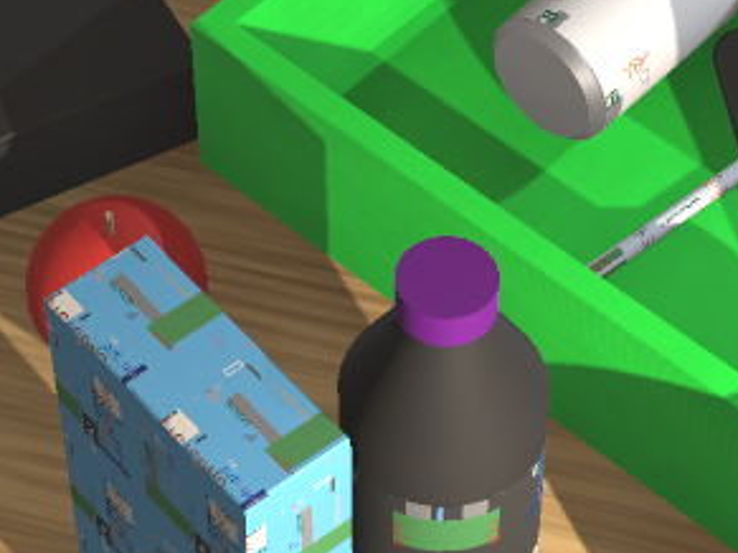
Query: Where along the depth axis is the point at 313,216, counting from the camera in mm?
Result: 1072
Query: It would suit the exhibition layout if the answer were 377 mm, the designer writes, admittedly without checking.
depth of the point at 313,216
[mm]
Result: 1072
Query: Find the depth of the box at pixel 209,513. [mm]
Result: 841
